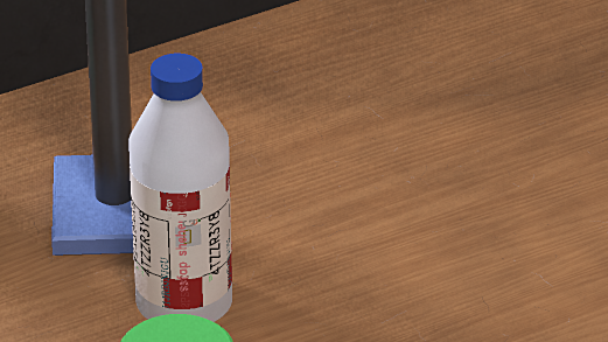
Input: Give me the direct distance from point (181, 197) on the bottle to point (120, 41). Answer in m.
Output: 0.12 metres
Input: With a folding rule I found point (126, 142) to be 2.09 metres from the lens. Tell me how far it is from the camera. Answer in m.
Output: 2.09 metres
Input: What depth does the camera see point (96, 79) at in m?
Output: 2.06 metres
